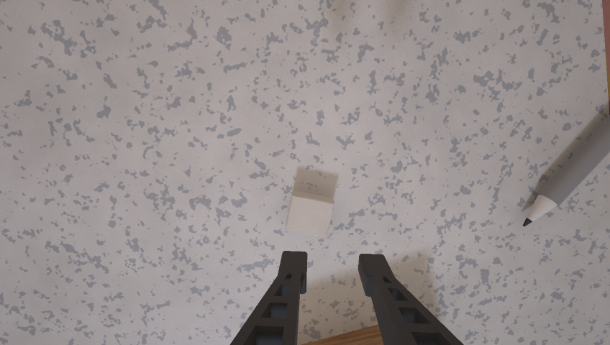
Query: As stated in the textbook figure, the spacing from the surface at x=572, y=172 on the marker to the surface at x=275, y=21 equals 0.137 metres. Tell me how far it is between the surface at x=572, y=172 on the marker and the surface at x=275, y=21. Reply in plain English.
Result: It comes to 0.137 metres.
